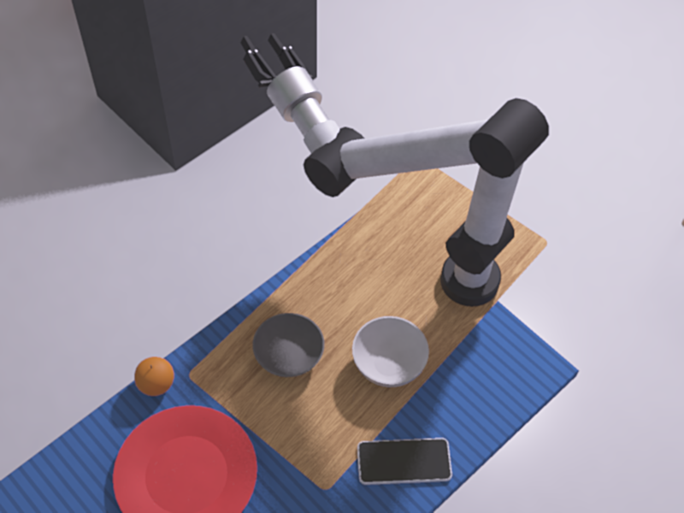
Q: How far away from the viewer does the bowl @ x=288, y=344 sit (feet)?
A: 6.1 ft
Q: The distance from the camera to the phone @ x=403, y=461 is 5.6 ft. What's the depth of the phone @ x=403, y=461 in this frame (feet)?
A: 5.6 ft
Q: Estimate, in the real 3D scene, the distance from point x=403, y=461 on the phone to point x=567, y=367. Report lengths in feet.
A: 1.2 ft
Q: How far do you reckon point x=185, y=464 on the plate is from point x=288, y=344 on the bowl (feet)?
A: 0.9 ft
